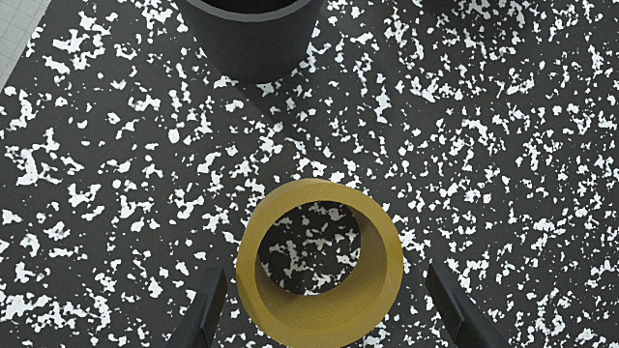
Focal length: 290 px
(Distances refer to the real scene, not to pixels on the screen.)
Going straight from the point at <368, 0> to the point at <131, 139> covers 0.192 metres.
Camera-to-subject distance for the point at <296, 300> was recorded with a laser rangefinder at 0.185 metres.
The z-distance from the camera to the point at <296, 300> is 0.185 metres.
